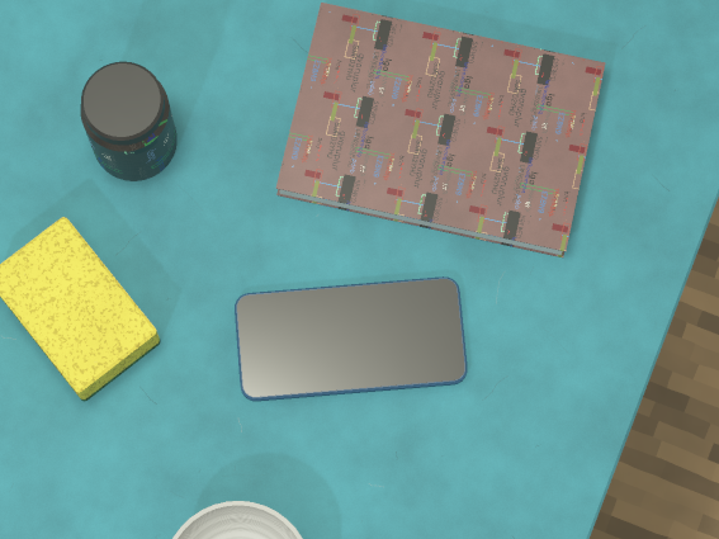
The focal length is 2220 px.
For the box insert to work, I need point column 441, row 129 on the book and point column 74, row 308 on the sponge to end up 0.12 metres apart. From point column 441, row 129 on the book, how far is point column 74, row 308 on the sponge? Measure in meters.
Roughly 0.29 metres
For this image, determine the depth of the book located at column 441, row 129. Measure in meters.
Roughly 1.58 metres
